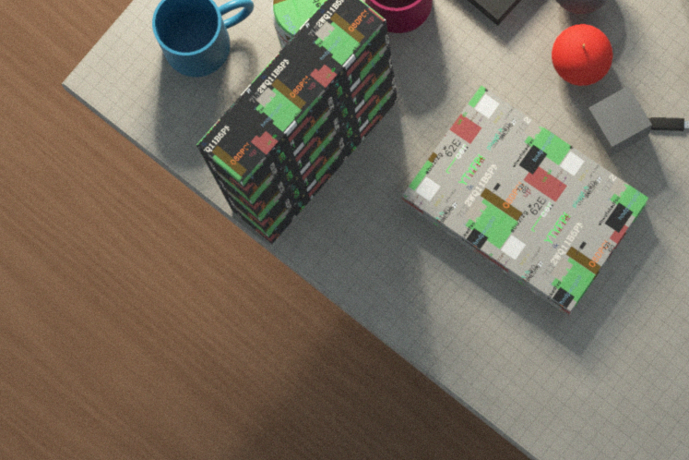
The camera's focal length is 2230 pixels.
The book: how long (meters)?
Probably 0.21 m.
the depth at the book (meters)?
Roughly 2.32 m.
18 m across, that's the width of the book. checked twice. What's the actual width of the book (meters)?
That 18 m doesn't fit this picture. I'd estimate 0.15 m.
